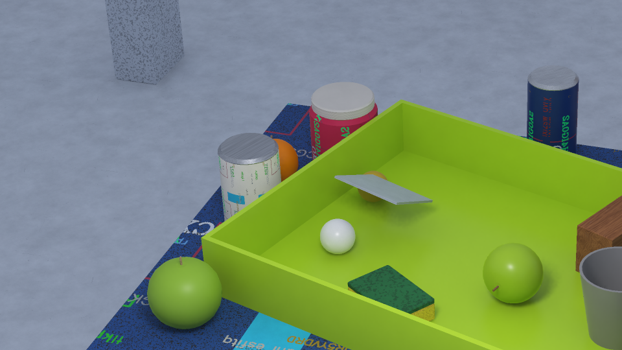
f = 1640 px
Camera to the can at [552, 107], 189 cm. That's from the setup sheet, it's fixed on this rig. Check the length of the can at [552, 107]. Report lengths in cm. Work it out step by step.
Depth ~ 189.0 cm (from the question)
Endpoints: (551, 146), (553, 66)
Size in the image = sqrt((553 - 551)**2 + (146 - 66)**2) = 80 px
Actual size = depth * size in the image / focal length = 189.0 * 80 / 1640 = 9.2 cm
